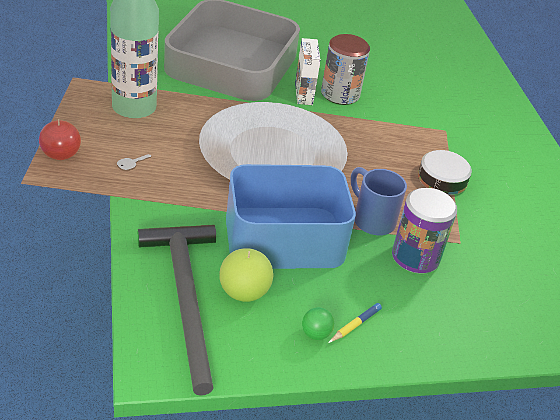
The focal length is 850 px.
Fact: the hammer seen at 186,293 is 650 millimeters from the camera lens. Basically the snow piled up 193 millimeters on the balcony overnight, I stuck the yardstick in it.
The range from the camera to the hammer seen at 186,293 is 650 millimeters.
